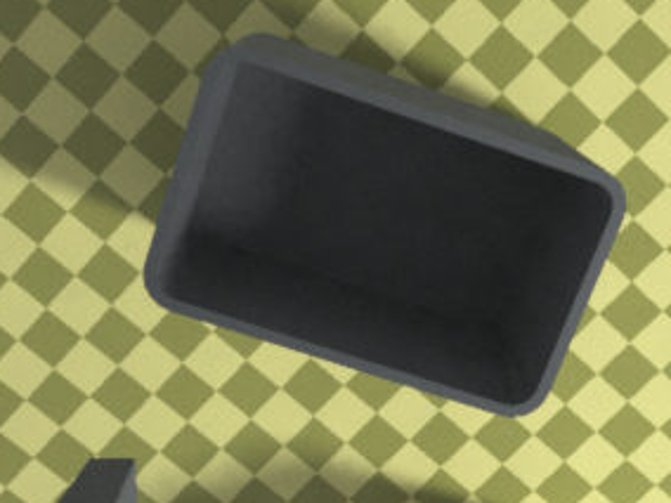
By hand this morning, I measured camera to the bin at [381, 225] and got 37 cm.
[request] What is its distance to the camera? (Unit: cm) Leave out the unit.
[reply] 37
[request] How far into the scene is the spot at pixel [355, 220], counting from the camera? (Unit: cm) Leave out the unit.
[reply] 36.9
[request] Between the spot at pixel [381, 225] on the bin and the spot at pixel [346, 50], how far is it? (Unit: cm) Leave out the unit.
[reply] 6.9
